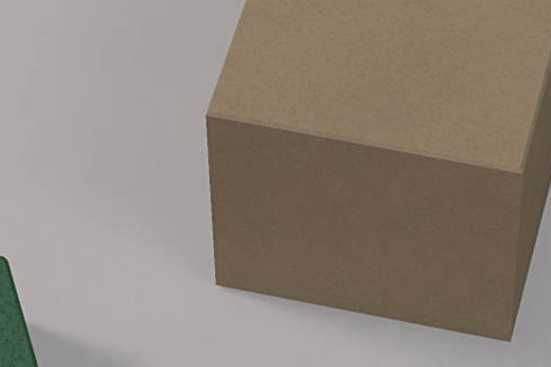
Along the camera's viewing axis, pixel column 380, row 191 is 698 mm out.
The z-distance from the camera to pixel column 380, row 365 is 729 mm.
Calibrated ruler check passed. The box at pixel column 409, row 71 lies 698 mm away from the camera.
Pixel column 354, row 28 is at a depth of 707 mm.
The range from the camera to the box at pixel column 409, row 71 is 698 mm.
